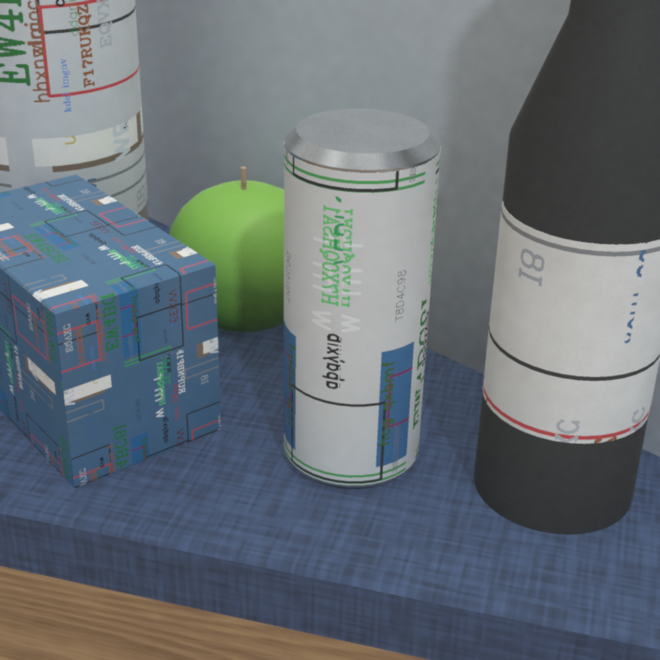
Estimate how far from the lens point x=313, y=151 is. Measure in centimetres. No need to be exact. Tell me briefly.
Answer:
Point x=313, y=151 is at a depth of 36 cm.
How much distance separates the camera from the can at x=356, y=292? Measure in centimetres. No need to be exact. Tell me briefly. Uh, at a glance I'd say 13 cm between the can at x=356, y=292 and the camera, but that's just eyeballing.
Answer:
The depth of the can at x=356, y=292 is 38 cm.
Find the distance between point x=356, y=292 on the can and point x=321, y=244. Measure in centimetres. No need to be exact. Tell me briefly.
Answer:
The 3D distance between point x=356, y=292 on the can and point x=321, y=244 comes to 2 cm.
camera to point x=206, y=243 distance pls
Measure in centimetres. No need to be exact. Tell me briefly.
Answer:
The z-distance from the camera to point x=206, y=243 is 49 cm.
